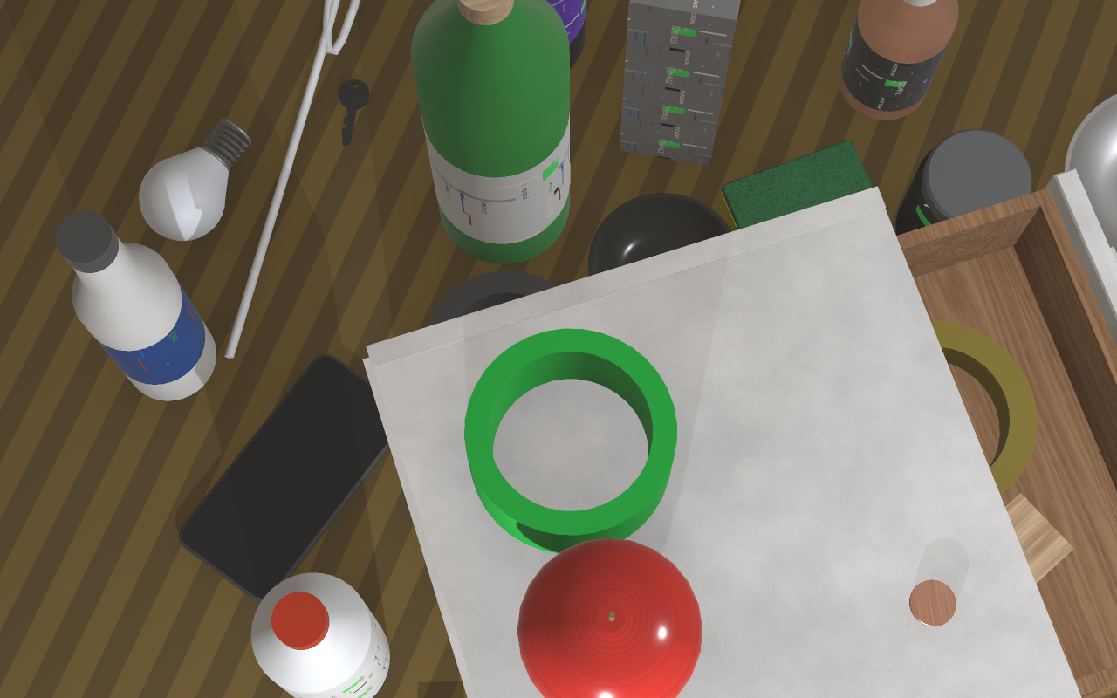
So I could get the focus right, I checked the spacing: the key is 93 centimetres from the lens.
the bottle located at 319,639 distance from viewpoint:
74.2 centimetres
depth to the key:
93 centimetres
